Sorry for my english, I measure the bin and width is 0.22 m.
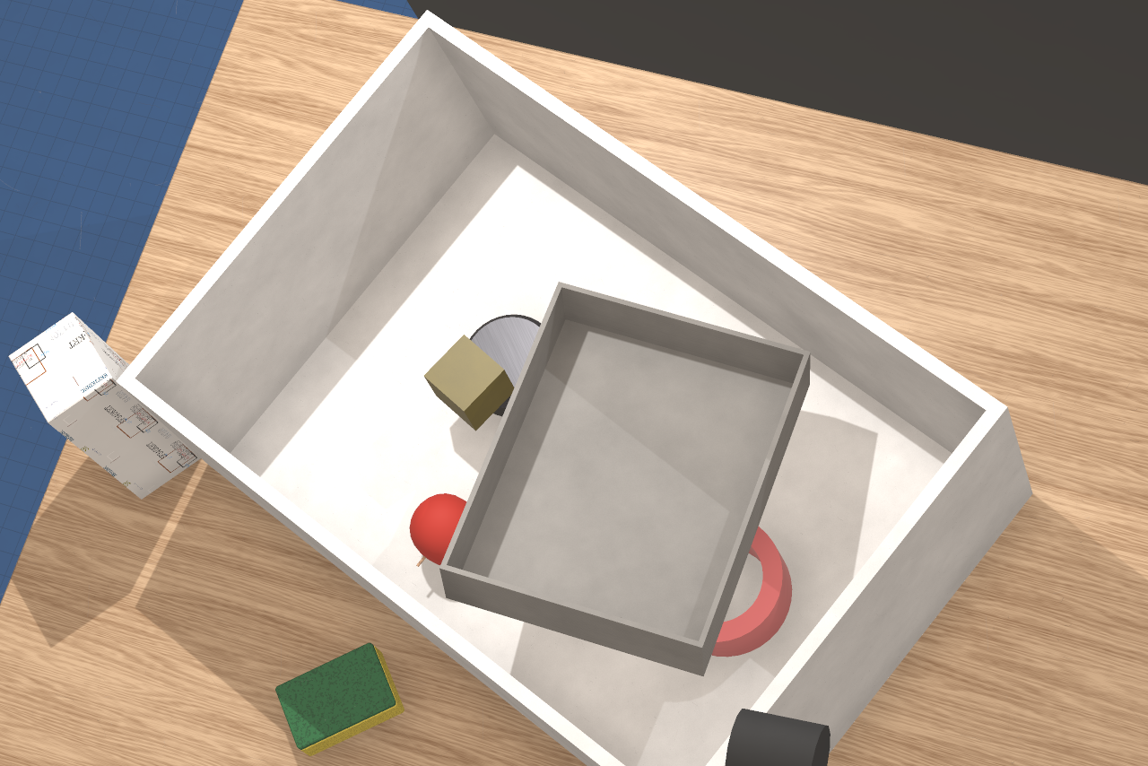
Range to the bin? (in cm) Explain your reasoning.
Actual size ~ 22.0 cm (given)
Edge pixels: (498, 427), (759, 522)
Size in pixels = sqrt((759 - 498)**2 + (522 - 427)**2) = 278 px
Focal length ~ 2980 px
Distance = focal length * actual size / size in pixels = 2980 * 22.0 / 278 = 235.8 cm
